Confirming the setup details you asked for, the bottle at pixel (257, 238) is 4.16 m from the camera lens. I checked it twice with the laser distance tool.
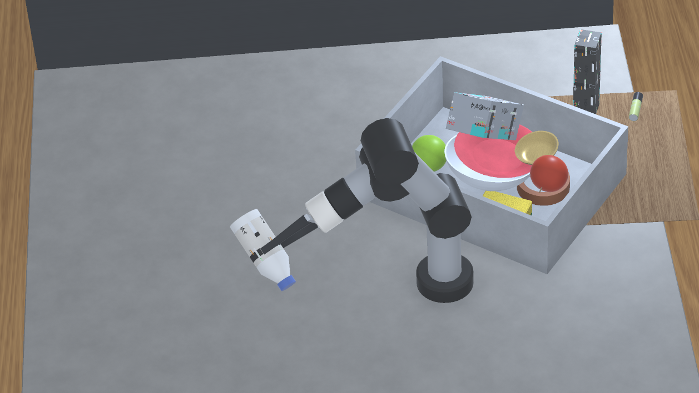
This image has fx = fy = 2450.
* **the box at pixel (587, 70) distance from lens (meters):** 4.57
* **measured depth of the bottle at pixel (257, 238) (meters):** 4.16
